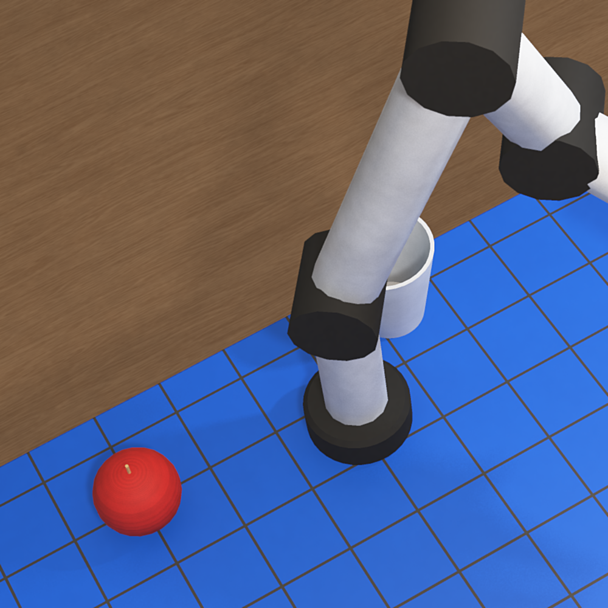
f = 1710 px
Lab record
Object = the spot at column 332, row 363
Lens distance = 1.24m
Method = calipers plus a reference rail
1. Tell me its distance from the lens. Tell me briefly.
The spot at column 332, row 363 sits 1.24m from the camera.
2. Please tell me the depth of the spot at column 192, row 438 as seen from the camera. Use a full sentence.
Along the camera's viewing axis, the spot at column 192, row 438 is 1.36m out.
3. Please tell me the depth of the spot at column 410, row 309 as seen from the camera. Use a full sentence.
The distance from the camera to the spot at column 410, row 309 is 1.36m.
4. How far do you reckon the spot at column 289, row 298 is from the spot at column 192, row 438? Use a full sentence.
As the crow flies, the spot at column 289, row 298 to the spot at column 192, row 438 is 1m.
